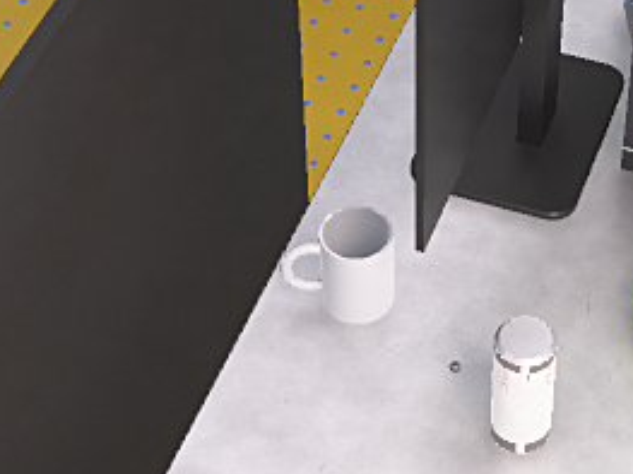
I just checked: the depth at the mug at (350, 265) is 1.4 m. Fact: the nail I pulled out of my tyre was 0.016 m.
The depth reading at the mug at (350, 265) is 1.4 m.
